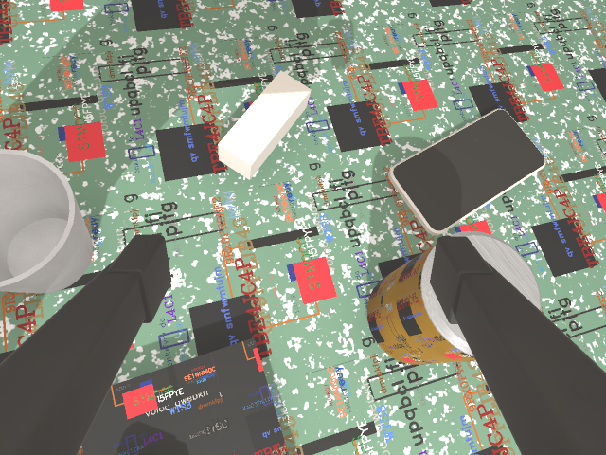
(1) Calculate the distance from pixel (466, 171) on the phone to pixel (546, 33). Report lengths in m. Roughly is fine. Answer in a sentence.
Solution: Taking depth into account, pixel (466, 171) on the phone and pixel (546, 33) are 0.23 m apart.
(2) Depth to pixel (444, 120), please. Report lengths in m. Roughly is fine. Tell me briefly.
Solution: Pixel (444, 120) is at a depth of 0.41 m.
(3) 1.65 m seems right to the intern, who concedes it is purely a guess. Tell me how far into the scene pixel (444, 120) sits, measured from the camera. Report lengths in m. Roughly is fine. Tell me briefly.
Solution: In camera coordinates, pixel (444, 120) has a depth of 0.41 m.
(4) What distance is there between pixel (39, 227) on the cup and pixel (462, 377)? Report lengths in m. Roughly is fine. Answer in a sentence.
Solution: Between pixel (39, 227) on the cup and pixel (462, 377), the distance is 0.34 m.
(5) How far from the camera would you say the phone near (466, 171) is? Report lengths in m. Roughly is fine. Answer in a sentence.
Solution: The distance from the camera to the phone near (466, 171) is 0.39 m.
